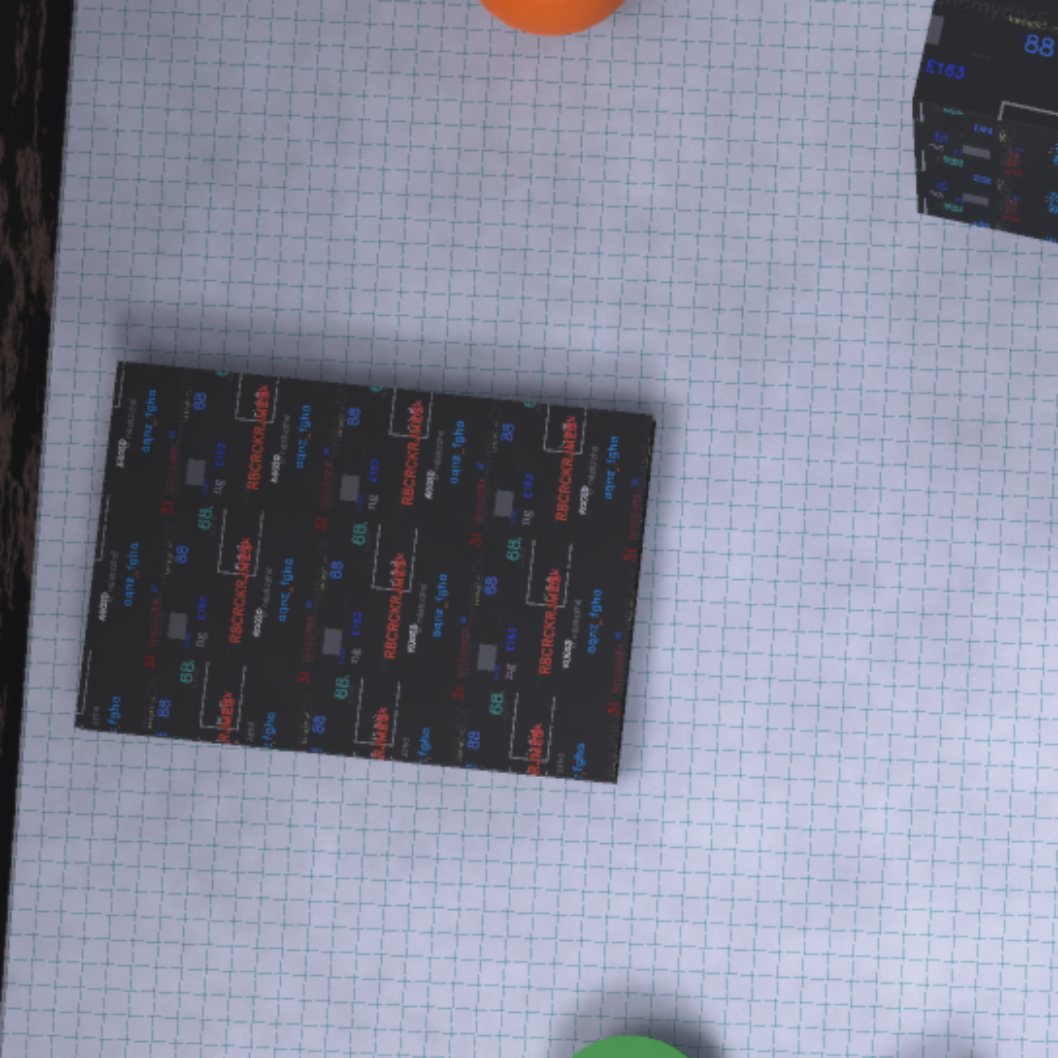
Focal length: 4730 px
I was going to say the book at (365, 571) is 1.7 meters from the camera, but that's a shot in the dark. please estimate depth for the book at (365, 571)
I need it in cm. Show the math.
Actual span: about 14.4 cm
Opposite edges: (346, 756), (384, 389)
Apparent span = sqrt((384 - 346)^2 + (756 - 389)^2) = 369 px
Distance = focal length * actual span / apparent span = 4730 * 14.4 / 369 = 184.6 cm
